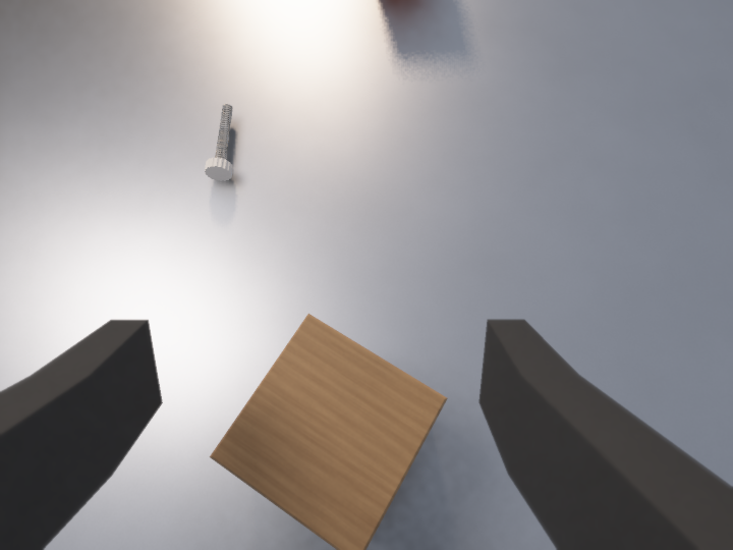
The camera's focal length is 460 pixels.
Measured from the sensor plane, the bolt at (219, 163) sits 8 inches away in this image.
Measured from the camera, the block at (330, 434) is 5 inches away.
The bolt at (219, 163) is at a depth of 8 inches.
